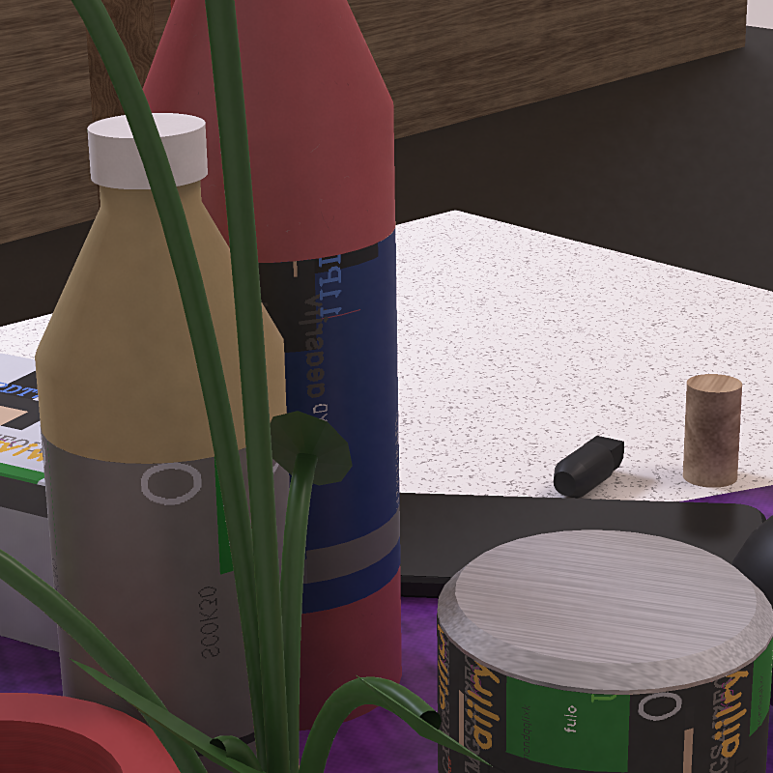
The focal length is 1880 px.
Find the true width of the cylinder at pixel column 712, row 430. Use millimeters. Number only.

21

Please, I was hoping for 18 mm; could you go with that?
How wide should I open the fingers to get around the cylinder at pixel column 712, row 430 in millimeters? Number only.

21

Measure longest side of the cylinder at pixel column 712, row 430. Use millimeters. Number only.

45

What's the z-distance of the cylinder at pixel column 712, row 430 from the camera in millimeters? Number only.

736

